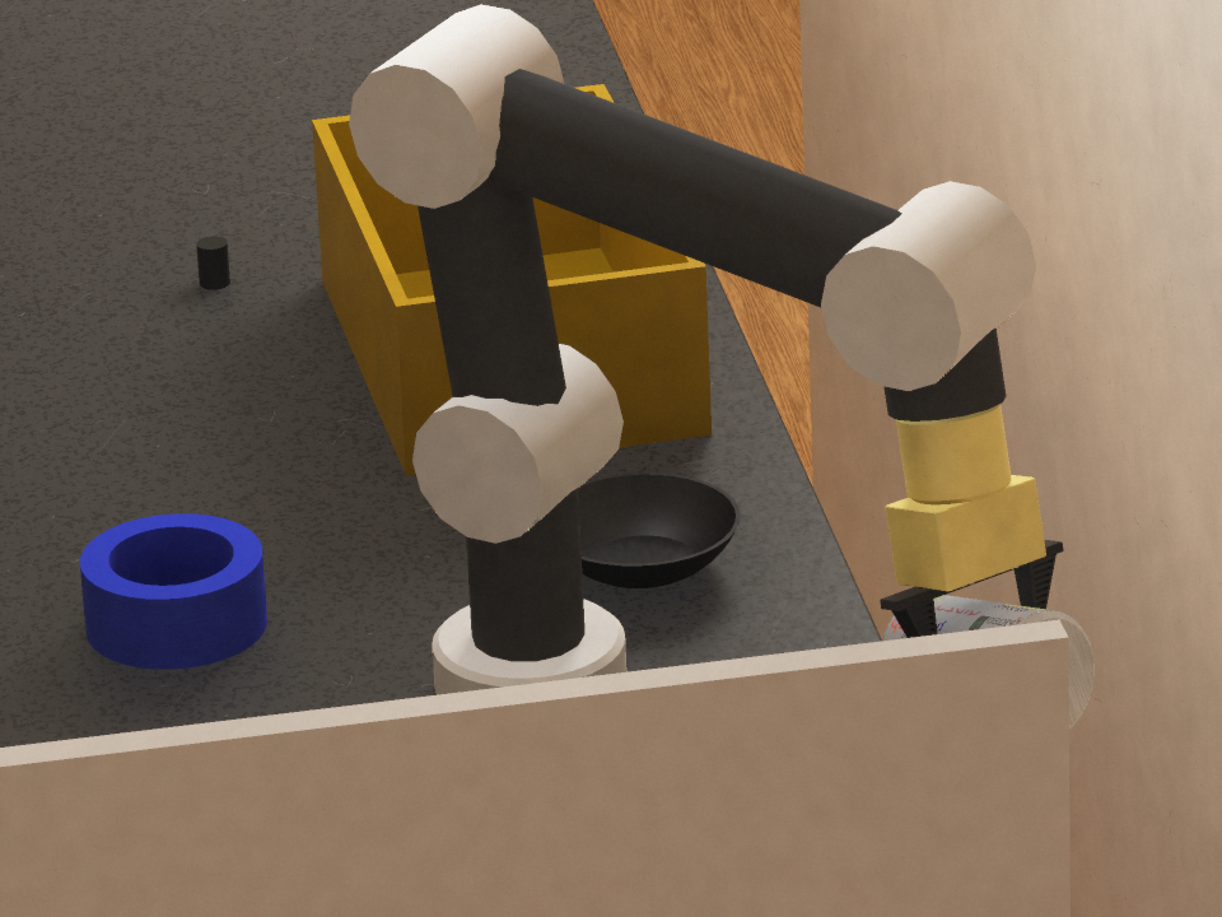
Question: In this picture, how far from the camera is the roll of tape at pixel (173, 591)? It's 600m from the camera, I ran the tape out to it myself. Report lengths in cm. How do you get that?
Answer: 600m can't be right, so I'll go by the picture.
Actual size ≈ 10.8 cm
Endpoints: (83, 598), (264, 584)
Apparent size = √((264 - 83)² + (598 - 584)²) = 182 px
Focal length ≈ 6330 px
Depth = focal length × actual size / apparent size = 6330 × 10.8 / 182 = 375.6 cm
